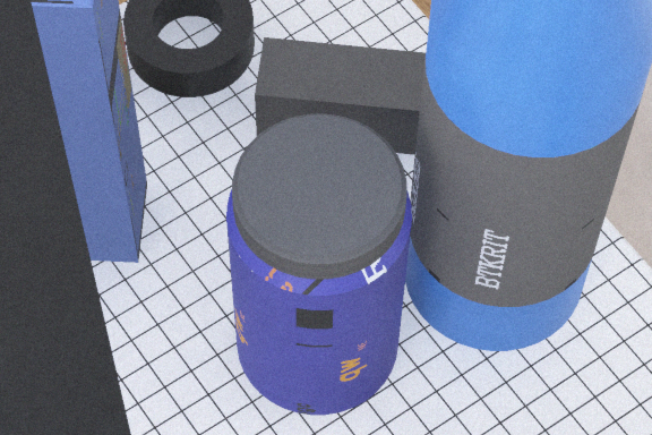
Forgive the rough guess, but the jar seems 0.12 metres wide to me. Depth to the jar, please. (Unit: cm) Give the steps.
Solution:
Actual span ≈ 6.4 cm
Opposite edges: (230, 264), (406, 264)
Span in pixels = 406 - 230 = 176 px
Focal length ≈ 1710 px
Distance = focal length × actual span / span in pixels = 1710 × 6.4 / 176 = 62.2 cm
